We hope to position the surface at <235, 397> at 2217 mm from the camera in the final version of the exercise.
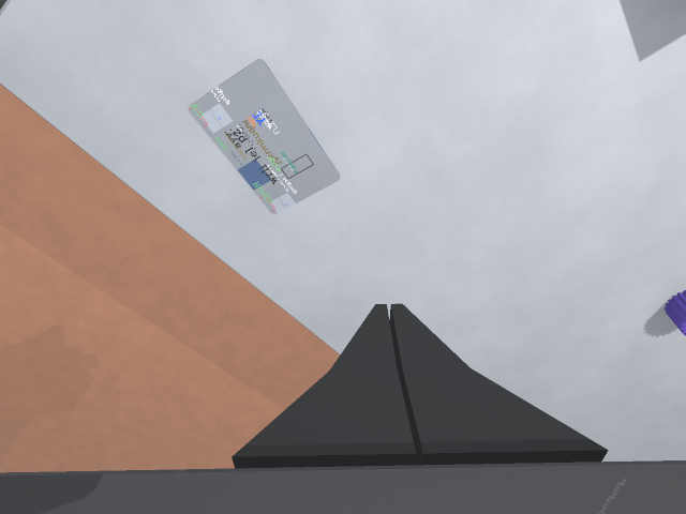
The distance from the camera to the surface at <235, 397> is 1531 mm.
